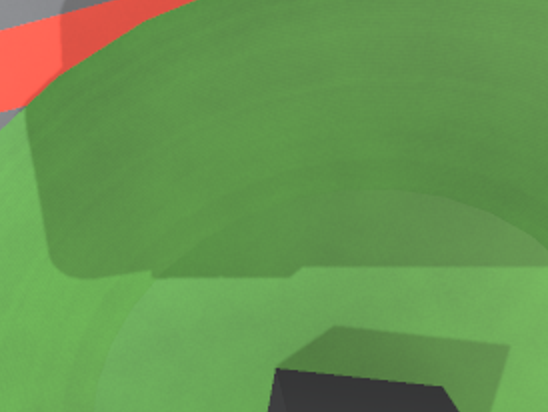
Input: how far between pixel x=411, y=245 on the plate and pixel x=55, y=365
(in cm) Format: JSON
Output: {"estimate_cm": 9.1}
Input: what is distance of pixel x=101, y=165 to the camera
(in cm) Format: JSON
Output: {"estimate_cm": 15.5}
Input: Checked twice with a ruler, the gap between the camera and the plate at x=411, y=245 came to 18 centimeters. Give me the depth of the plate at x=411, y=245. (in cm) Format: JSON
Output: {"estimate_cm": 18}
